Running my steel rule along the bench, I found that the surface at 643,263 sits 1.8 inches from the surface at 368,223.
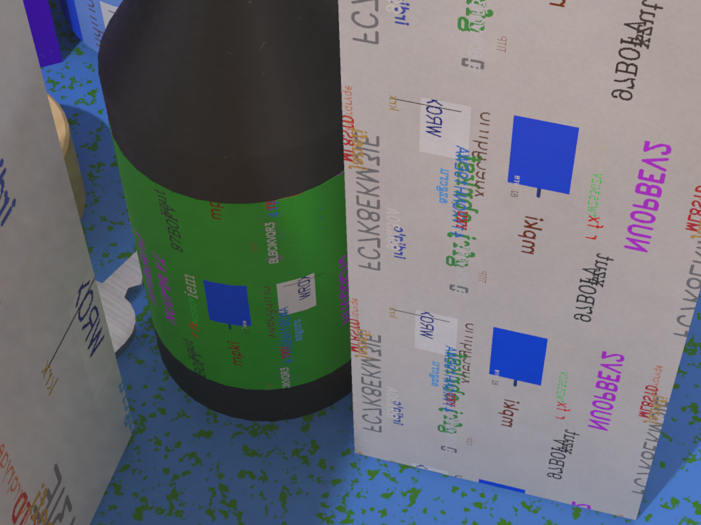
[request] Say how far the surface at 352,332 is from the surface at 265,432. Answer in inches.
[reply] Straight line: 2 inches.
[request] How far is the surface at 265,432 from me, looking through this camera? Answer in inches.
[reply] Depth: 12.5 inches.
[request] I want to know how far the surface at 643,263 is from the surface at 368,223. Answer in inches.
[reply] 1.8 inches, going by the figure you gave.
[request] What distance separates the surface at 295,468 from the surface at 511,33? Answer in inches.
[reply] 5.2 inches
